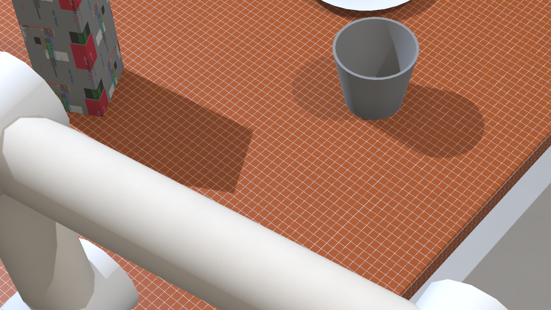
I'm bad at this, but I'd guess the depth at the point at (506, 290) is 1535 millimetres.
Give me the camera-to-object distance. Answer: The depth is 1912 millimetres.
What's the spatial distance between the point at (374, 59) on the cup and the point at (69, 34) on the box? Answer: I'd say 326 millimetres.
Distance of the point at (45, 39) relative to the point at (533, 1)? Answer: It's about 557 millimetres.
